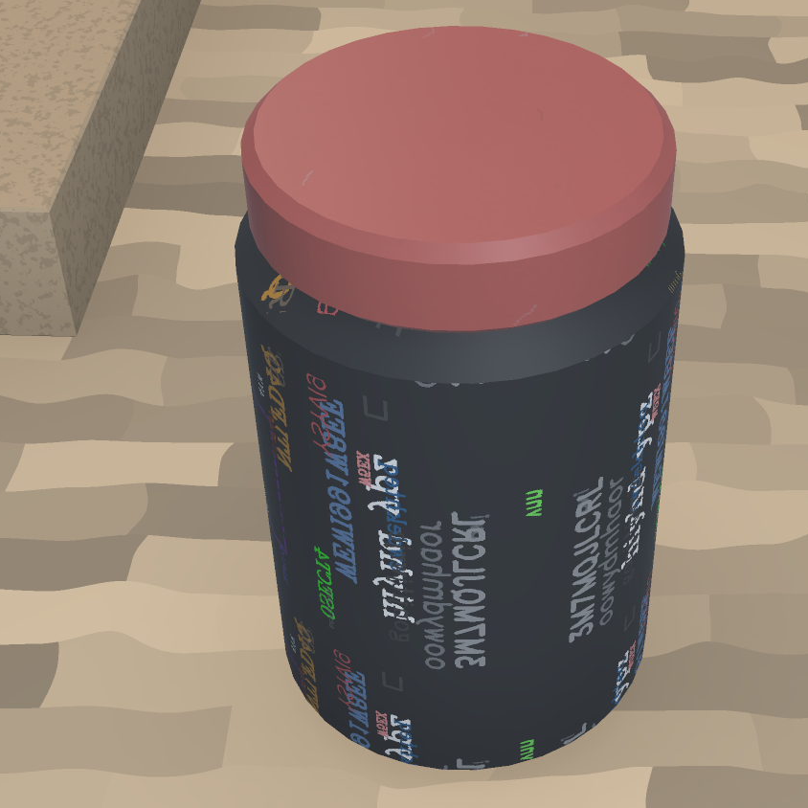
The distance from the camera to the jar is 21.3 cm.
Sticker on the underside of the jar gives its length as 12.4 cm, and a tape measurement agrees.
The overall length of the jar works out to 12.4 cm.
